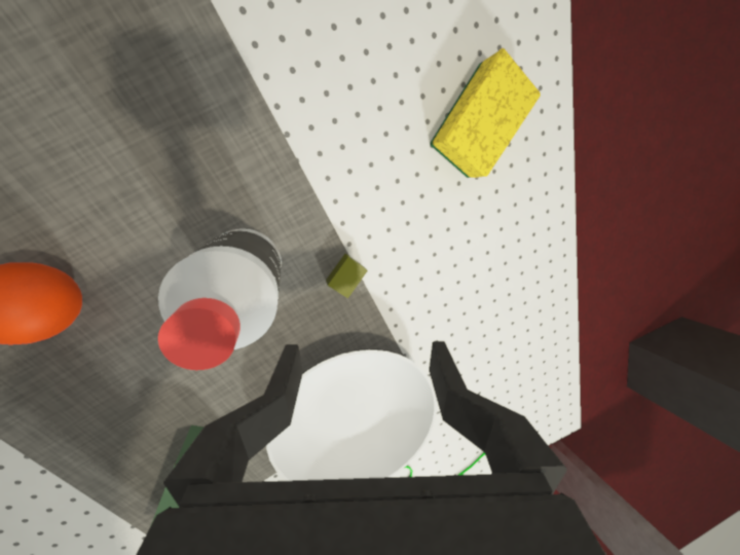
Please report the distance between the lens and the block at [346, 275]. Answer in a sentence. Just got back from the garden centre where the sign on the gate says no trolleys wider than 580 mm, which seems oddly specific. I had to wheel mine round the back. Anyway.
In camera coordinates, the block at [346, 275] has a depth of 265 mm.
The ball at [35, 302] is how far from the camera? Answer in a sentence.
Seen from the camera, the ball at [35, 302] lies at a depth of 183 mm.
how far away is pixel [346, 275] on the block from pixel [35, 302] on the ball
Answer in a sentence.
Taking depth into account, pixel [35, 302] on the ball and pixel [346, 275] on the block are 212 mm apart.
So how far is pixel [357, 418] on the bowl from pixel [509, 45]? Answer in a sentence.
The straight-line distance between pixel [357, 418] on the bowl and pixel [509, 45] is 416 mm.
